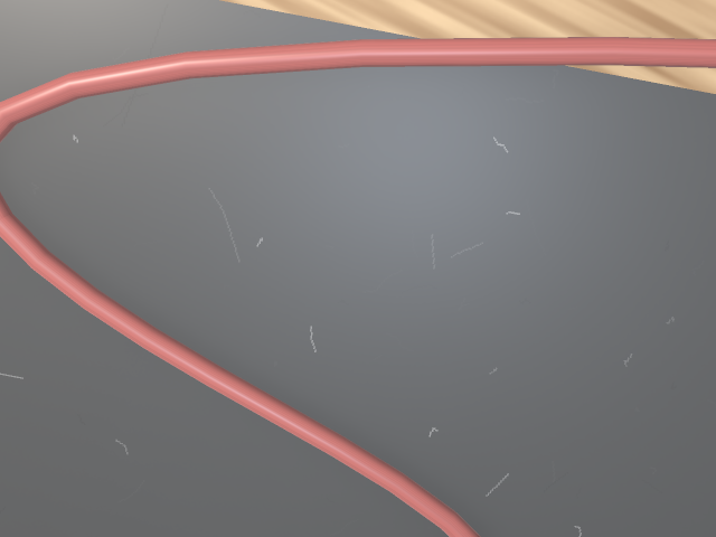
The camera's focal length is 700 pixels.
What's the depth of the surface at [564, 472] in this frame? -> Its depth is about 17.5 centimeters.
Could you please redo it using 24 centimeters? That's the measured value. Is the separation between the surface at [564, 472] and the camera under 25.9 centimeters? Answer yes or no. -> Yes
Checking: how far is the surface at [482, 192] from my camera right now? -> Depth: 21.6 centimeters.
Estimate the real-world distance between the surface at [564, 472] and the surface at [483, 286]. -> 7.3 centimeters
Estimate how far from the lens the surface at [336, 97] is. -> 21.2 centimeters from the camera.
